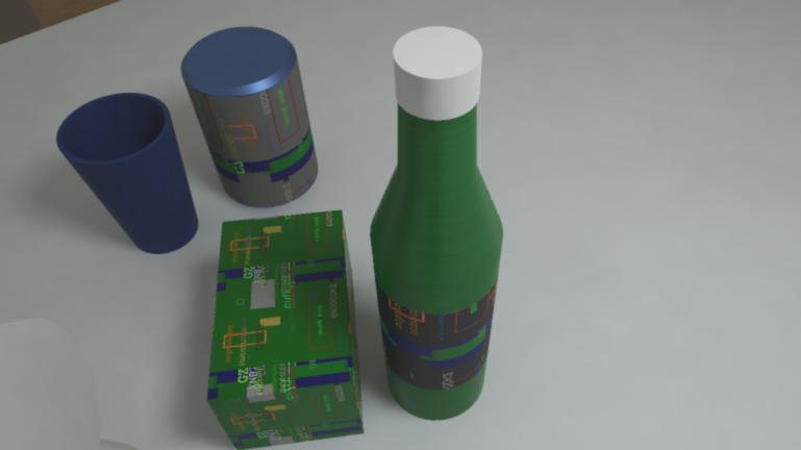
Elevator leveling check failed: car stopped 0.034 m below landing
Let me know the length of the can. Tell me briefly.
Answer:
About 0.125 m, I think.
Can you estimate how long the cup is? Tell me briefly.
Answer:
0.108 m, roughly.
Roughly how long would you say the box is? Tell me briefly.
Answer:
Looks like 0.132 m.
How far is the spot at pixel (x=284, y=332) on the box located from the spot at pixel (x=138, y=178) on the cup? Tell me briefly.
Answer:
0.142 m or so.
